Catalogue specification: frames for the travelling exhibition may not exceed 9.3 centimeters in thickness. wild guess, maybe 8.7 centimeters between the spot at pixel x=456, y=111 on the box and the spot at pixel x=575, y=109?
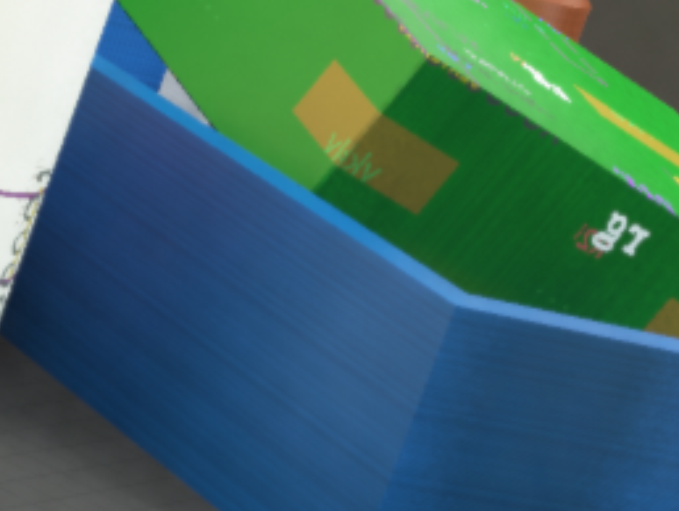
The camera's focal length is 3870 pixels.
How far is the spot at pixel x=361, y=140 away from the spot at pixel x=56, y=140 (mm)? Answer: ~98 mm
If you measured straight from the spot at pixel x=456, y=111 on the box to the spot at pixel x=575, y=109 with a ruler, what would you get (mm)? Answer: ~92 mm
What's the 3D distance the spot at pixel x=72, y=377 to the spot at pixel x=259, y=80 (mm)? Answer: ~93 mm
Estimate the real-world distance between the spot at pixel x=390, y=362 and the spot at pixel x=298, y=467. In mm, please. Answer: ~39 mm
